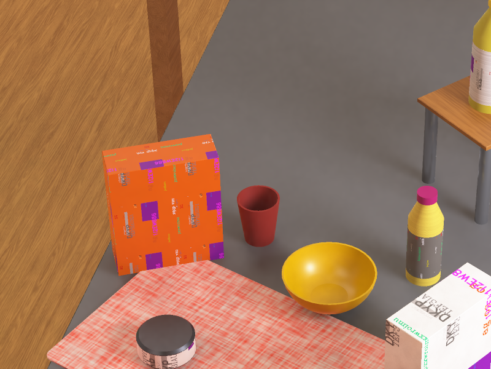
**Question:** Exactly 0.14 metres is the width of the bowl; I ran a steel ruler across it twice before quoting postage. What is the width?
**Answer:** Using the given value, 0.14 metres.

